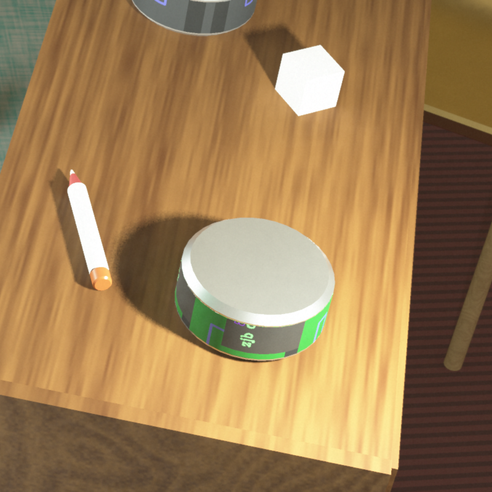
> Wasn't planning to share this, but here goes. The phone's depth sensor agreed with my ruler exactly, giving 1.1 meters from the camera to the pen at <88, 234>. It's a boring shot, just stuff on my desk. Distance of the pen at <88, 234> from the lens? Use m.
1.1 meters
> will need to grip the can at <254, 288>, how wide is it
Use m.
approximately 0.08 meters
